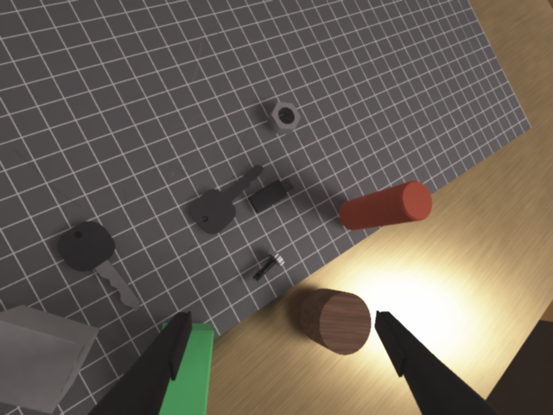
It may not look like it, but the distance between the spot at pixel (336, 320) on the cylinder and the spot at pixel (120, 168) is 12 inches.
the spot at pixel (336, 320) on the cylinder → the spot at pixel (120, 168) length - 12 inches
